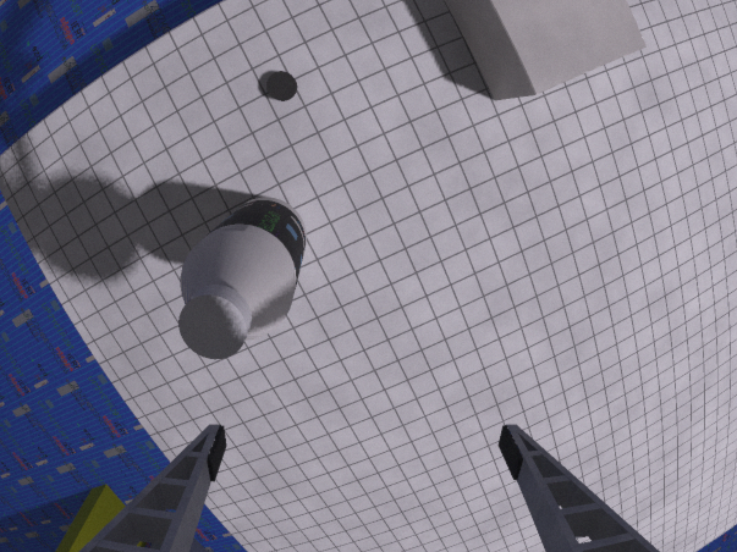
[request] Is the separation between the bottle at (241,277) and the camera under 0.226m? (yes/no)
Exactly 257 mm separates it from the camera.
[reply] No.
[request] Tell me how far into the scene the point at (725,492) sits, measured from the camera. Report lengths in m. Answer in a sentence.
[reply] That's 0.62m.
